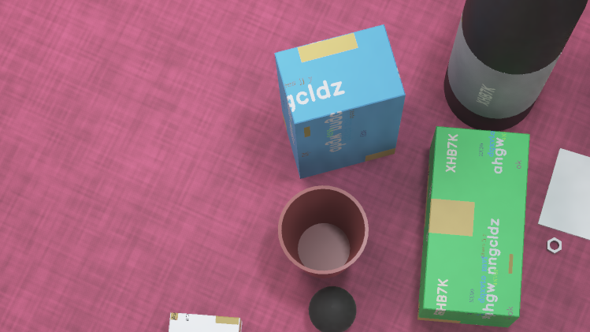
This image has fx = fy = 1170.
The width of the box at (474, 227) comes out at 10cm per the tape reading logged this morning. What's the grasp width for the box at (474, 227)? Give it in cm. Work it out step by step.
Real size = 10.0 cm (as stated)
So the width is 10.0 cm.
